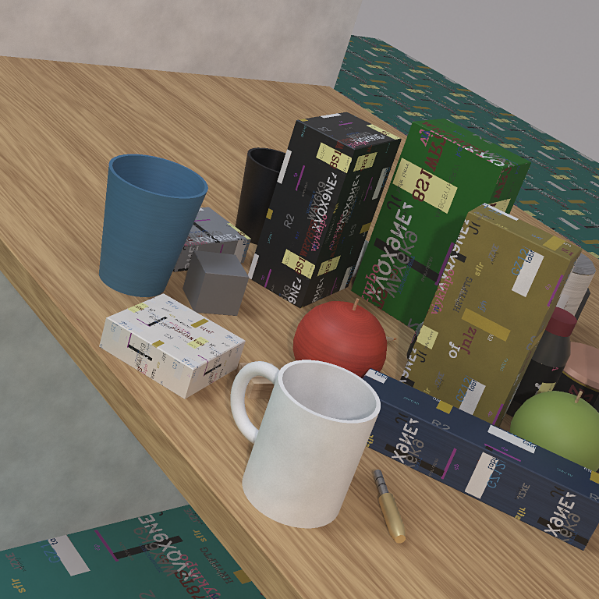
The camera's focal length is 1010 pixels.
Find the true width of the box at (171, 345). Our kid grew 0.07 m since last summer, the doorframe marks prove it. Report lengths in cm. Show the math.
Distance ≈ 78.9 cm
Edge pixels: (117, 313), (224, 375)
Span in pixels = √((224 - 117)² + (375 - 313)²) = 124 px
True span = distance · span in pixels / focal length = 78.9 · 124 / 1010 = 9.7 cm
